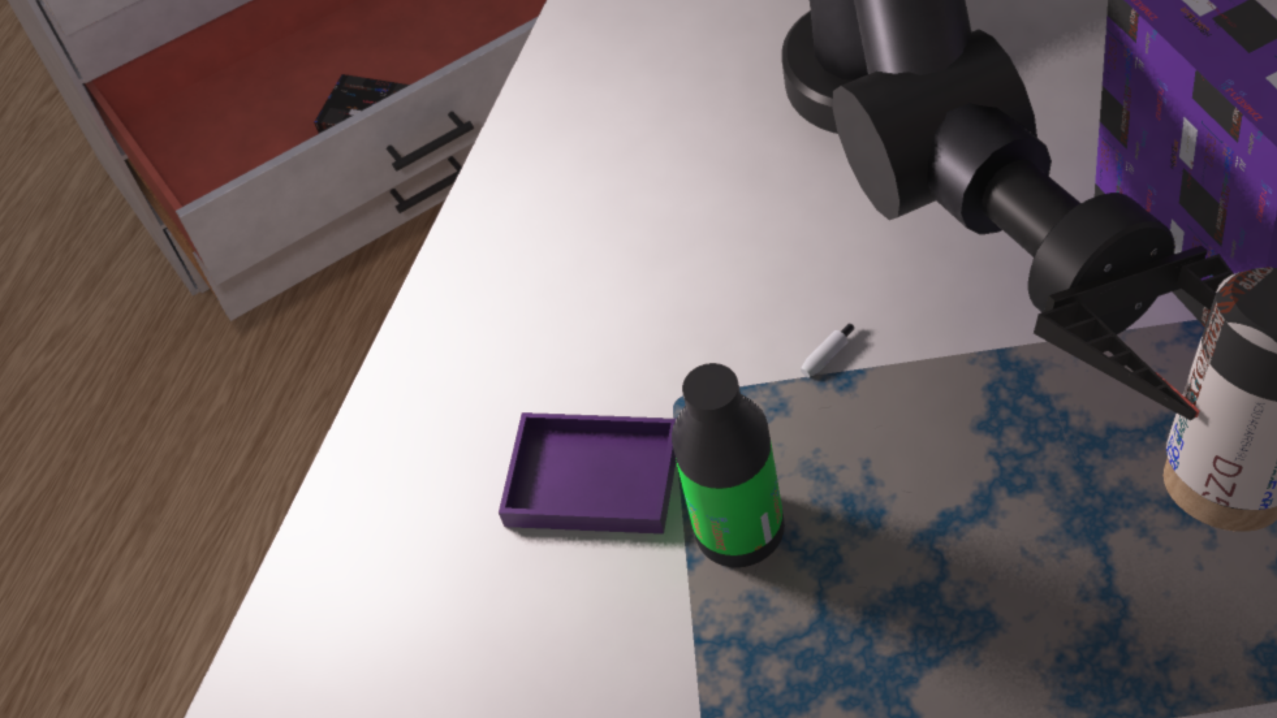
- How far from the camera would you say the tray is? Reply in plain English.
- Its depth is about 44.4 inches.
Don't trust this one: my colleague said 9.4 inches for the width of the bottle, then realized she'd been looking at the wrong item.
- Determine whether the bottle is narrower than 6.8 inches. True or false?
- true
